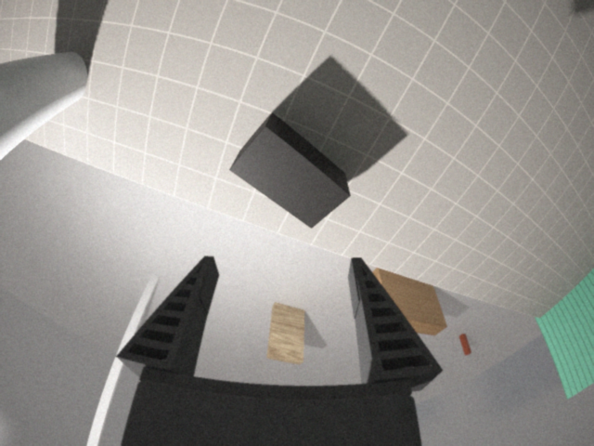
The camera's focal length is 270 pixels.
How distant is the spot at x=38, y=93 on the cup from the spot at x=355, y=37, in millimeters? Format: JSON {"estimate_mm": 239}
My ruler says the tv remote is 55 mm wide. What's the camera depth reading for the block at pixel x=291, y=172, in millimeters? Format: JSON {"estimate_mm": 191}
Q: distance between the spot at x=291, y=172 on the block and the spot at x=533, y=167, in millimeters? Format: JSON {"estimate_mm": 262}
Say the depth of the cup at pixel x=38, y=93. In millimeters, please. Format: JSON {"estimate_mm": 114}
